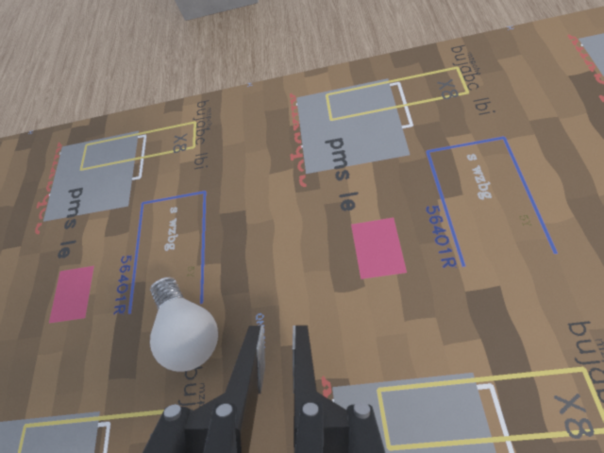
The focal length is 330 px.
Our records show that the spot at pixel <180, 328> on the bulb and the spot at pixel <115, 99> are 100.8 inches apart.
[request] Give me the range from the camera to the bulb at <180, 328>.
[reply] 7.8 inches
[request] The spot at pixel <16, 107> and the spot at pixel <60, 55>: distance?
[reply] 21.1 inches
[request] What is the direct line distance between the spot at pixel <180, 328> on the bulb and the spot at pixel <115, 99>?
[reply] 100.8 inches
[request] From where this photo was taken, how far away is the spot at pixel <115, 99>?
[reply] 88.8 inches
